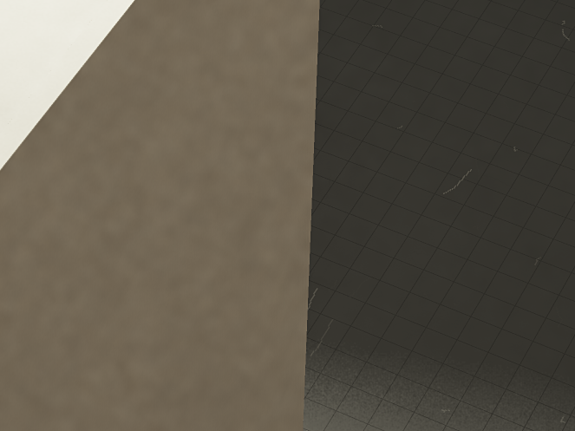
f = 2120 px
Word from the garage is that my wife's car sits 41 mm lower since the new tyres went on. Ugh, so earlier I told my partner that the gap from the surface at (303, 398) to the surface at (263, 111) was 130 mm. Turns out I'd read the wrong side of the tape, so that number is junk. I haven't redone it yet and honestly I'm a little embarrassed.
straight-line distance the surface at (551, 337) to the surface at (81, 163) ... 521 mm
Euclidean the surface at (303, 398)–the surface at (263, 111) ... 222 mm
